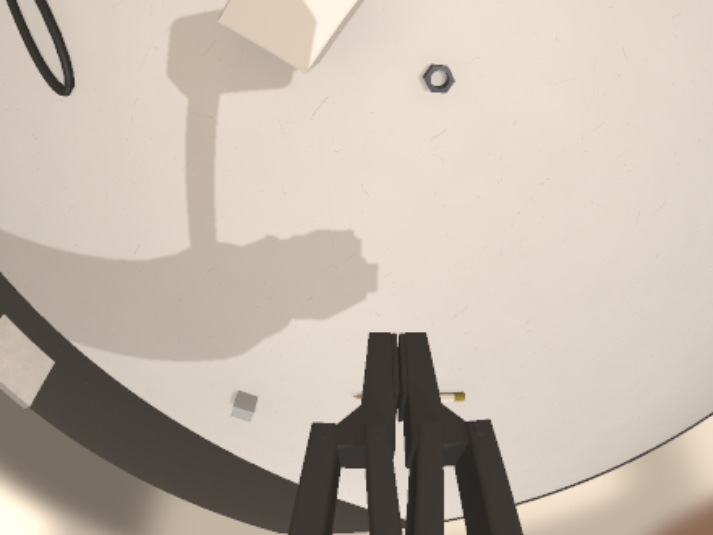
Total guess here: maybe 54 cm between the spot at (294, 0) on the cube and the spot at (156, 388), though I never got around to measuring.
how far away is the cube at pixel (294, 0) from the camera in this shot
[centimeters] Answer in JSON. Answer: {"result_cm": 9.9}
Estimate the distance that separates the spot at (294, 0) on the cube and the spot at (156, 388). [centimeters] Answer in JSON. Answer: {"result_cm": 40.7}
